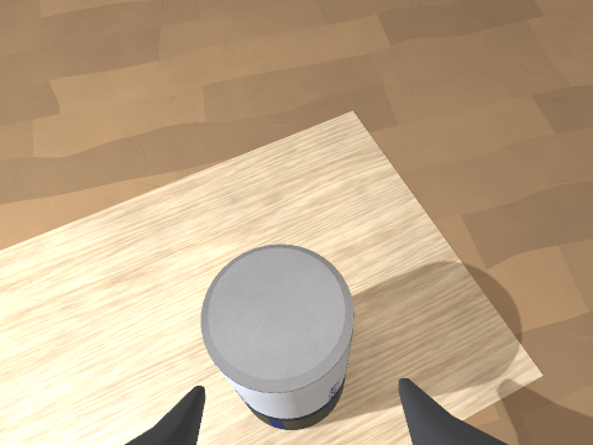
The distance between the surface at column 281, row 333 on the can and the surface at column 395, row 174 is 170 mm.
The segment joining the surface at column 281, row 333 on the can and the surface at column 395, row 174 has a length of 170 mm.
